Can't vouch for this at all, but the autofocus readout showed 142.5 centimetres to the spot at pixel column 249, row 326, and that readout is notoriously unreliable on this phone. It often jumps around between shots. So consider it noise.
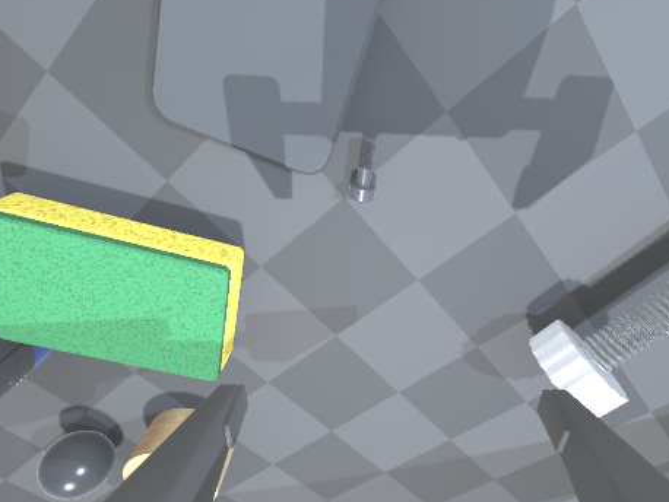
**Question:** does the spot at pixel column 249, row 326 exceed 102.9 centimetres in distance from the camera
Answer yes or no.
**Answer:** no

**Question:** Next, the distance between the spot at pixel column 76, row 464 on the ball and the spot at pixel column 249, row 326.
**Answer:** About 13.8 centimetres, straight-line.

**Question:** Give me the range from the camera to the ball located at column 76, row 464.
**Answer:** Close to 24 centimetres.

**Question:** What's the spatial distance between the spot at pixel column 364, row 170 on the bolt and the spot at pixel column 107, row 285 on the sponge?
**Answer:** The distance is about 12.5 centimetres.

